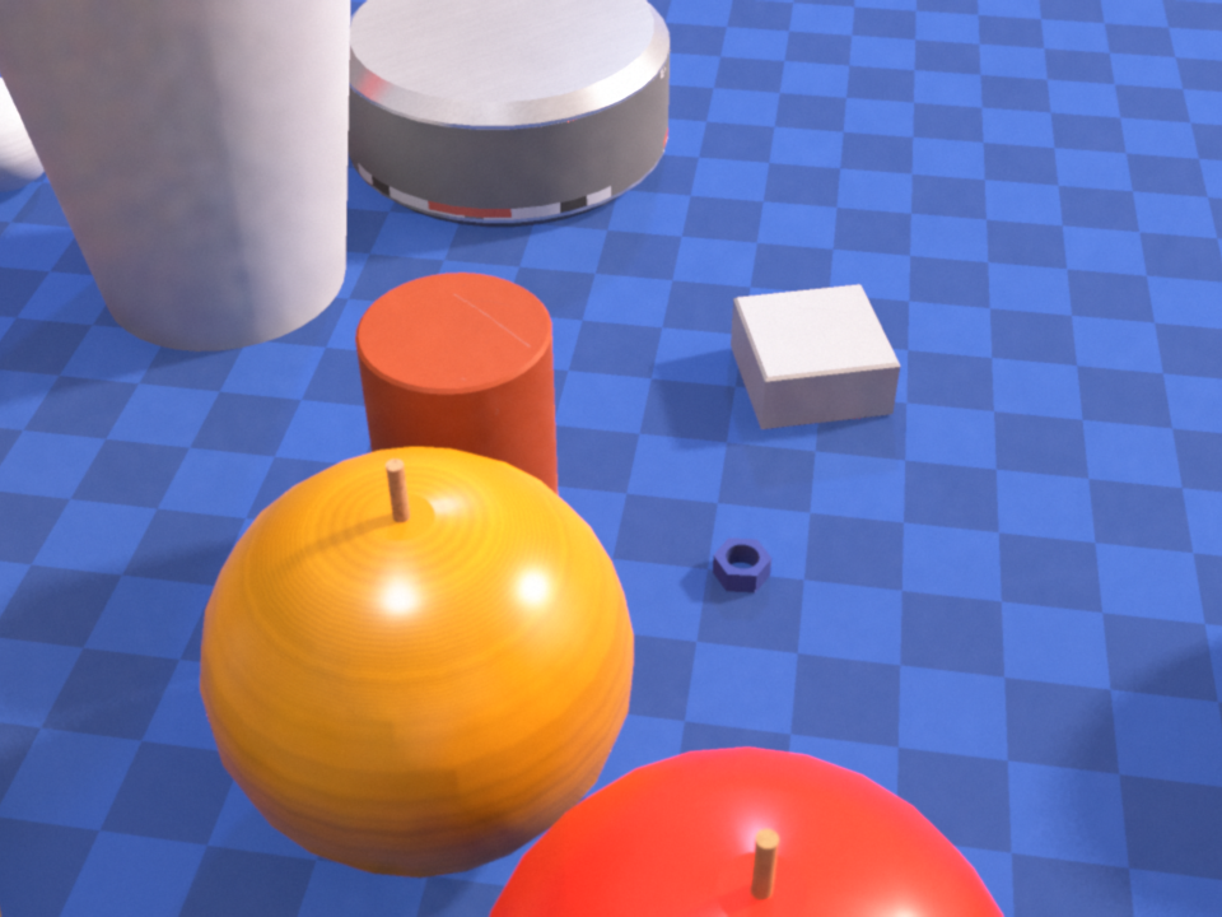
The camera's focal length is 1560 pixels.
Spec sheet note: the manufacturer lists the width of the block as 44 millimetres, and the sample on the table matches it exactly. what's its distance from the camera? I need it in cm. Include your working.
Real span = 4.4 cm (as stated)
Edges: (737, 365), (890, 347)
Apparent span = √((890 - 737)² + (365 - 347)²) = 154 px
Distance from the camera = focal length × real span / apparent span = 1560 × 4.4 / 154 = 44.6 cm
